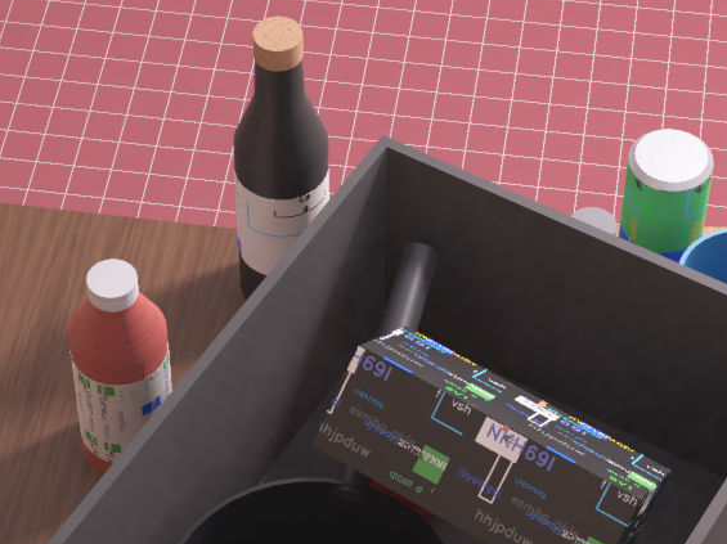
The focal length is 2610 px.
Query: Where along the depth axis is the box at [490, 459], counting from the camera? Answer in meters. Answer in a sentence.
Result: It's 1.42 meters away.
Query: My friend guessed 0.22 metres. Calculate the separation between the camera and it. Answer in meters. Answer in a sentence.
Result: I'd estimate 1.42 meters.
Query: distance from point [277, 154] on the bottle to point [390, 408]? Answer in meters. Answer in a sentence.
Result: The distance is about 0.24 meters.
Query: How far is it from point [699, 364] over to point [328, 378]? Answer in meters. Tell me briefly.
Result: Looks like 0.24 meters.
